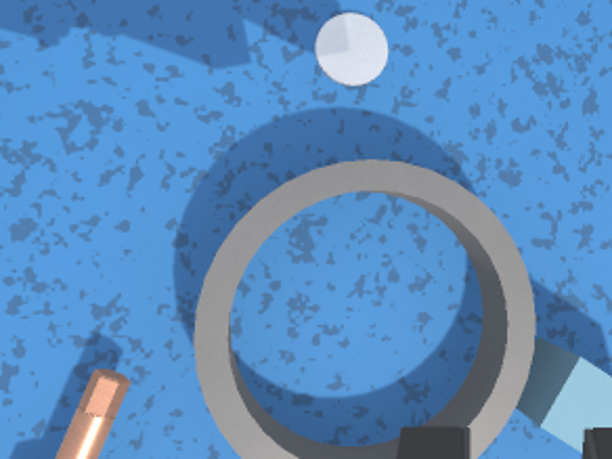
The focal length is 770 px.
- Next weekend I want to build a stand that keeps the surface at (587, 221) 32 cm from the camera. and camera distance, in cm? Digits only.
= 23.8
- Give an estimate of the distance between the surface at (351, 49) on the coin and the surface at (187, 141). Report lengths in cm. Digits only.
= 5.4
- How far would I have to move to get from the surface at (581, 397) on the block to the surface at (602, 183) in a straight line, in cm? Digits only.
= 7.2
